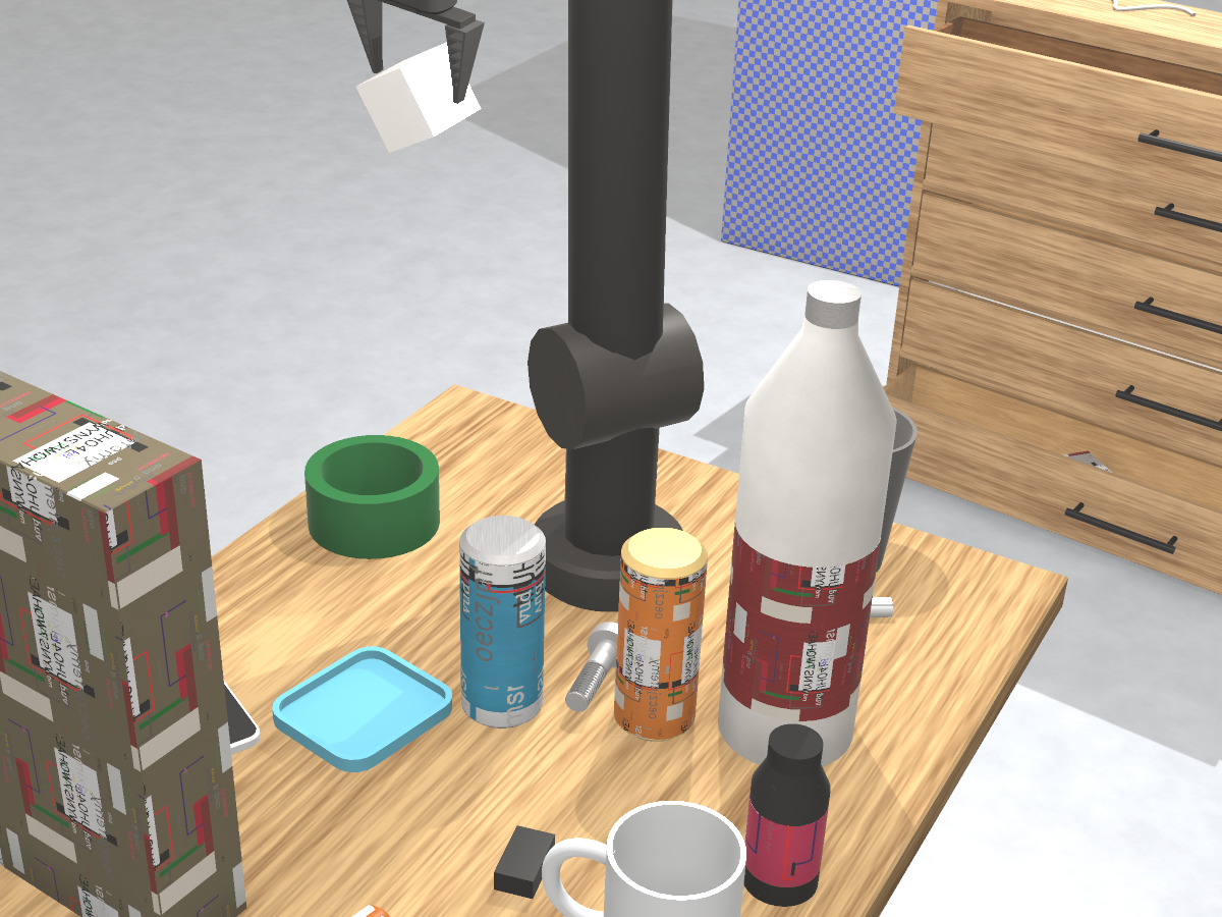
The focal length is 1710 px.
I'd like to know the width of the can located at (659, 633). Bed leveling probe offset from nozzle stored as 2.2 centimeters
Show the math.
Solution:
Distance from the camera ≈ 106.1 cm
Endpoints: (617, 631), (700, 637)
Span in pixels = √((700 - 617)² + (637 - 631)²) = 83 px
Real span = distance from the camera × span in pixels / focal length = 106.1 × 83 / 1710 = 5.1 cm
